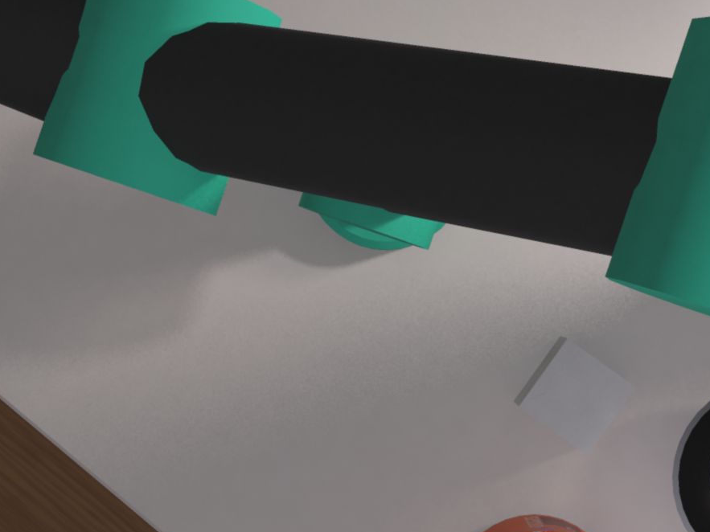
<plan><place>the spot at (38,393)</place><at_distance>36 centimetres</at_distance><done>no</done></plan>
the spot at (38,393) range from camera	108.8 centimetres
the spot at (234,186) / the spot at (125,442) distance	14.3 centimetres
